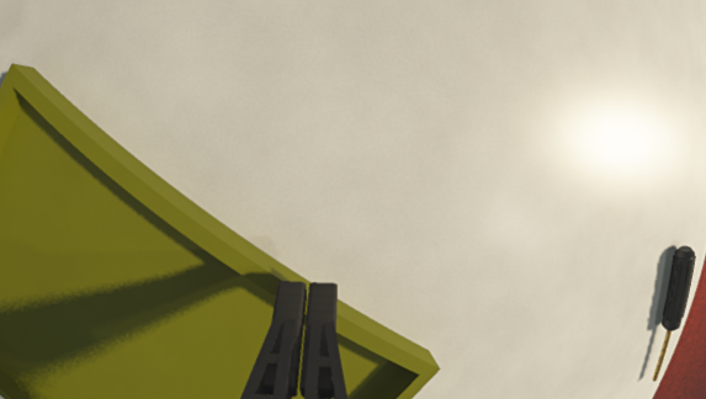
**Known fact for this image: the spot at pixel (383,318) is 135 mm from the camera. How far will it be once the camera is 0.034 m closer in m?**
0.101

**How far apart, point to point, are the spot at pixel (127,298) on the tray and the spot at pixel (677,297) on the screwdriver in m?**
0.295

